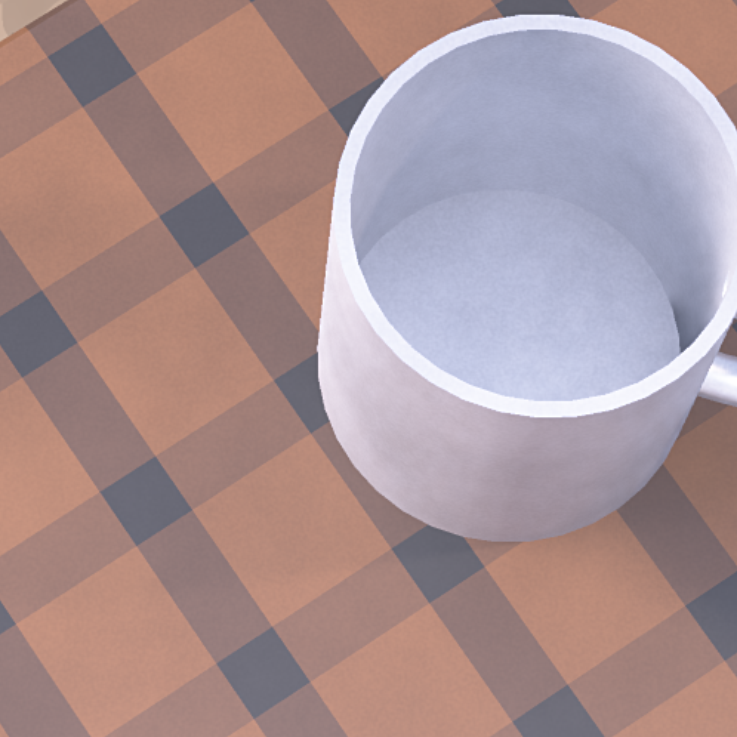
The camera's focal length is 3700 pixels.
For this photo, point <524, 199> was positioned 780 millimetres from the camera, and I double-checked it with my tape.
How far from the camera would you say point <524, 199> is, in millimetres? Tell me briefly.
Based on your figure, 780 millimetres.
